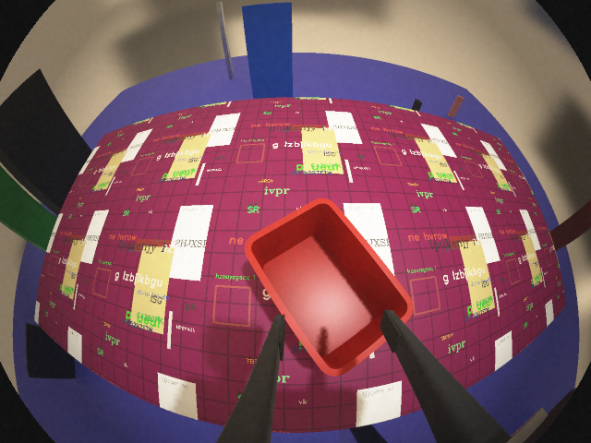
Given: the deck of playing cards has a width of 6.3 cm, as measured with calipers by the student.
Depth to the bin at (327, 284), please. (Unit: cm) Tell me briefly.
Somewhere near 20.6 cm.
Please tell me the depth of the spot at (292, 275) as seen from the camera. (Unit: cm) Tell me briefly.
21.1 cm, roughly.
